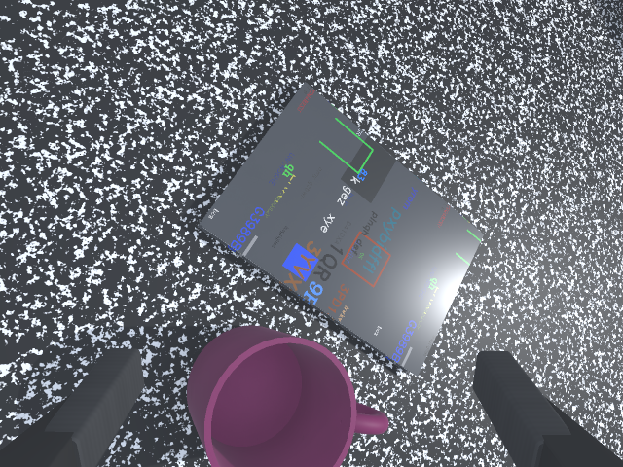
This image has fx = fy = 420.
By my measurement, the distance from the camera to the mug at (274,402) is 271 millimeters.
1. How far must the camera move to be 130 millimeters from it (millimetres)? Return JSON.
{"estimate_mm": 141}
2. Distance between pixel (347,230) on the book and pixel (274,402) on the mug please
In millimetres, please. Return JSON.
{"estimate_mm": 124}
